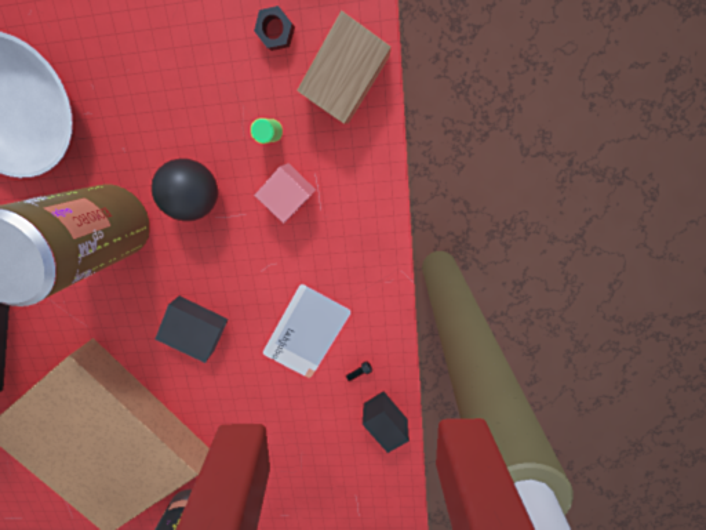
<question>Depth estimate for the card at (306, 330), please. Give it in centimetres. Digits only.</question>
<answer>39.9</answer>
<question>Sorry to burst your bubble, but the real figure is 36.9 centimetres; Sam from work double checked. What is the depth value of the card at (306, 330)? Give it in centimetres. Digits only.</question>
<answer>36.9</answer>
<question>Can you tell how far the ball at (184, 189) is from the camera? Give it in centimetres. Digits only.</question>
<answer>29.1</answer>
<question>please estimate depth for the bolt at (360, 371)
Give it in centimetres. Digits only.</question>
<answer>36.9</answer>
